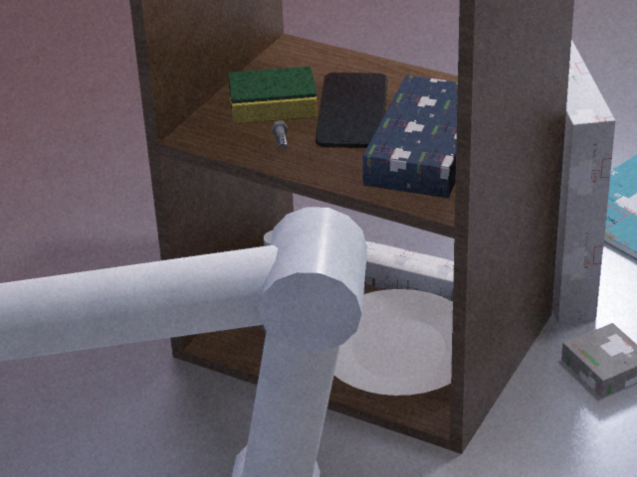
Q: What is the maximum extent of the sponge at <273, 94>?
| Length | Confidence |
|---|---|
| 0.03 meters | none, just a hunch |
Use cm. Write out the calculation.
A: Distance: about 170.7 cm
Edge pixels: (229, 98), (316, 91)
Span in pixels = sqrt((316 - 229)^2 + (98 - 91)^2) = 87 px
Focal length: about 1520 px
Real span = distance * span in pixels / focal length = 170.7 * 87 / 1520 = 9.8 cm
